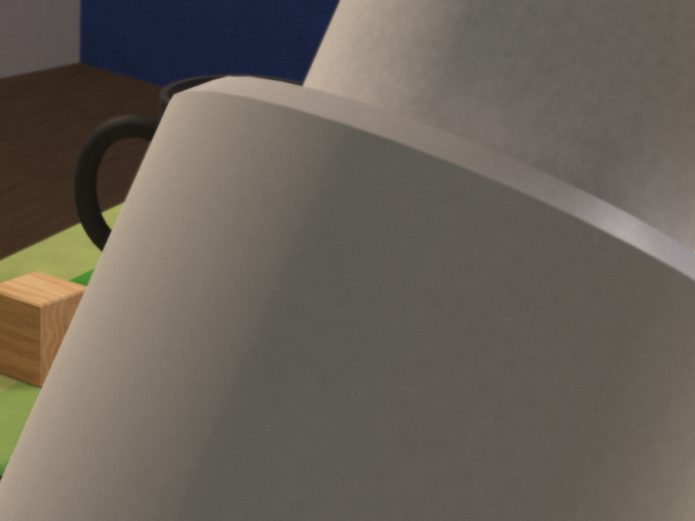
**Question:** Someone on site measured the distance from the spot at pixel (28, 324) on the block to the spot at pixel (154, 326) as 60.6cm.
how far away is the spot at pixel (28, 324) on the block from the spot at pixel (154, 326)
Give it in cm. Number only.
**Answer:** 60.6

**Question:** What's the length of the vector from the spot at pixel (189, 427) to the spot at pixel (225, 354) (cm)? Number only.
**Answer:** 0.6

